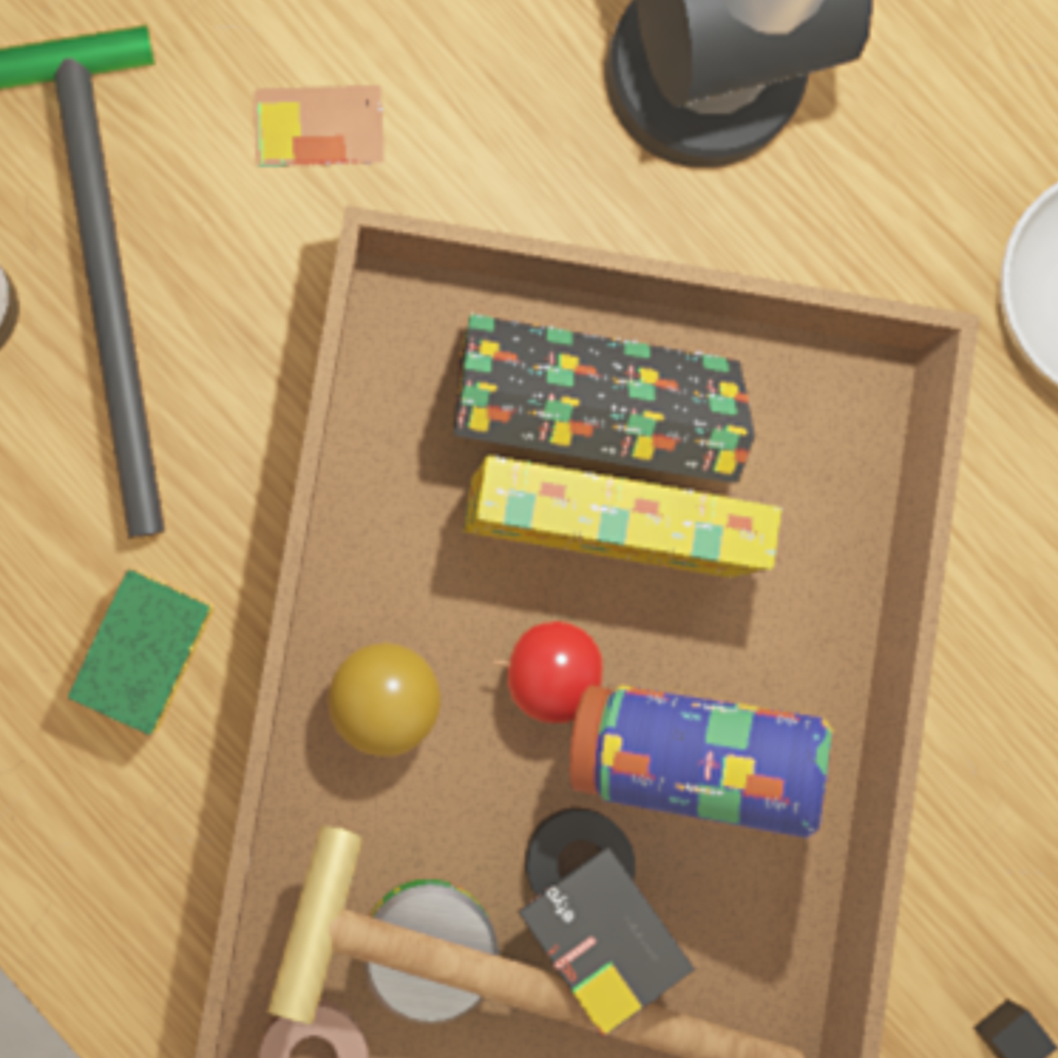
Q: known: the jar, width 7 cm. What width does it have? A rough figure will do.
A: 7 cm
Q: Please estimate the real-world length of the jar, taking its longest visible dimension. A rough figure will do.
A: 15 cm
